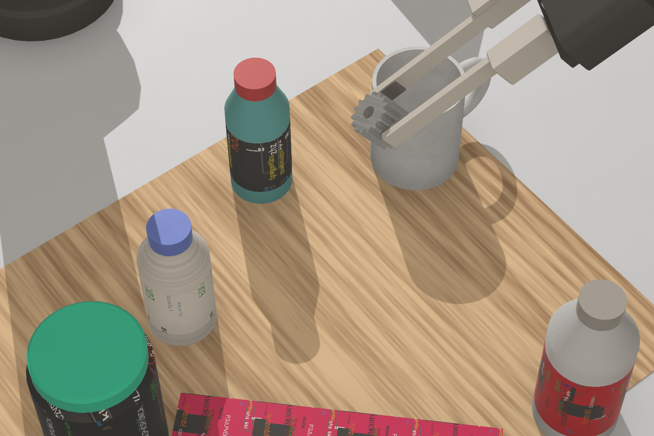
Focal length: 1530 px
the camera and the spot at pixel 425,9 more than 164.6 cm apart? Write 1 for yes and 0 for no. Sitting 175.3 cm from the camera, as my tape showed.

1

